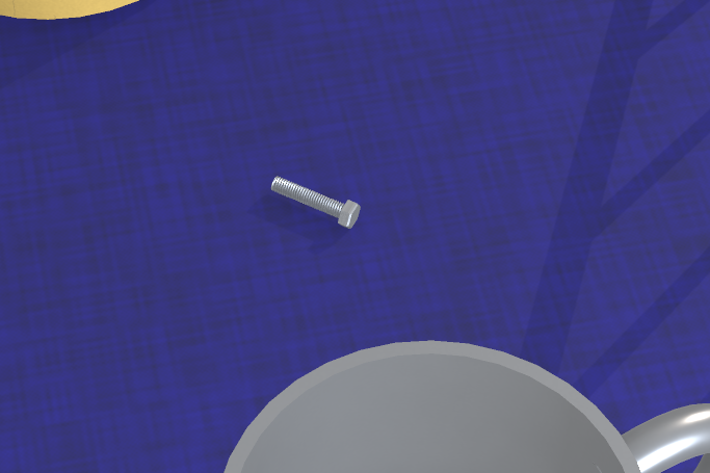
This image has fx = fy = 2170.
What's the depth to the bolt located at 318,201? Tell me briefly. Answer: Maybe 53.1cm.
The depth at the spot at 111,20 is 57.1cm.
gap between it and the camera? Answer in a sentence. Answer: That's given as 57.1cm.
